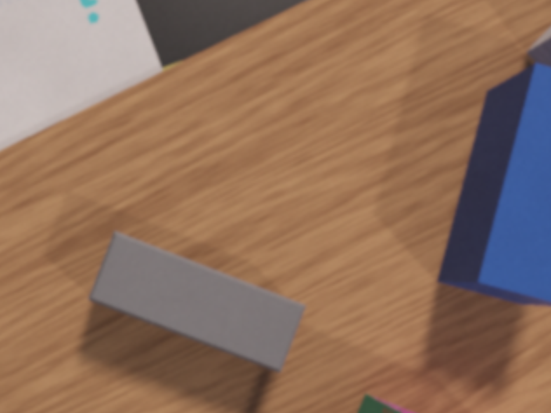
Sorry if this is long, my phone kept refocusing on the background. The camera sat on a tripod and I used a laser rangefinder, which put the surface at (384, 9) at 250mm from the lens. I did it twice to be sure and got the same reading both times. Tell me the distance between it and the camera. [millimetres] 250mm.
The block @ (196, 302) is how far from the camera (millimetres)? 204mm.
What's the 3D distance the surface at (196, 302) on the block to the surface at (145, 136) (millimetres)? 65mm.
